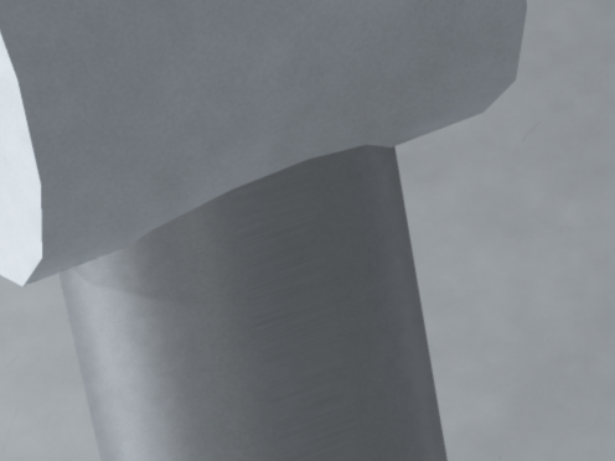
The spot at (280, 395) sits 716 millimetres from the camera.
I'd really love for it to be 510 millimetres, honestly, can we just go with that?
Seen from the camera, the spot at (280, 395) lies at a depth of 716 millimetres.
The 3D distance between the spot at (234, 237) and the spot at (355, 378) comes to 50 millimetres.
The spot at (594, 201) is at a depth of 1692 millimetres.
